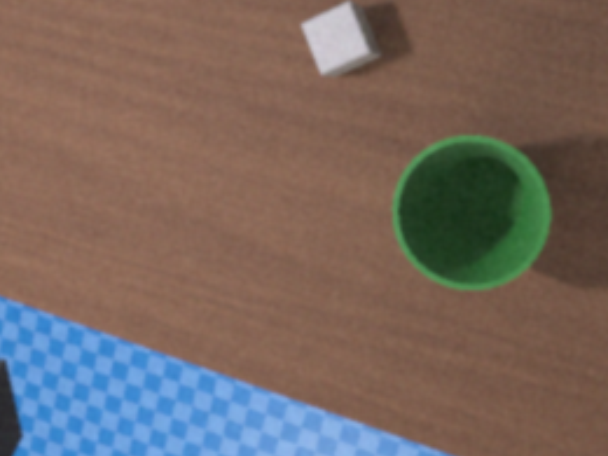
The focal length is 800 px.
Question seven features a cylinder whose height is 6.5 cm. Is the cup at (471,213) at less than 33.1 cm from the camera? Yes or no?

No

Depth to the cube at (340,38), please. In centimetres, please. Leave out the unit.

45

